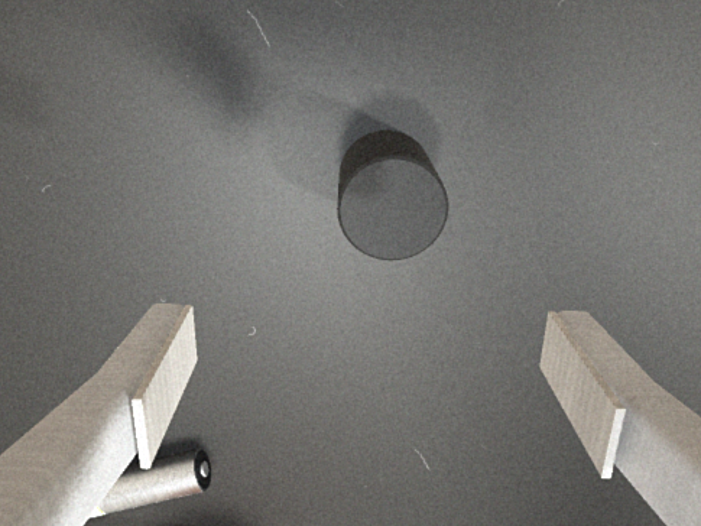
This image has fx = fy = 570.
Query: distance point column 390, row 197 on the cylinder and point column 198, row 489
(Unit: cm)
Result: 18.4 cm
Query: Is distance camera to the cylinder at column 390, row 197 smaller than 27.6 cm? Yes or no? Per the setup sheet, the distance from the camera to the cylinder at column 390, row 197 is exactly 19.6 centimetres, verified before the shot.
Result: Yes
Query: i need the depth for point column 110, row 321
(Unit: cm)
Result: 26.9 cm
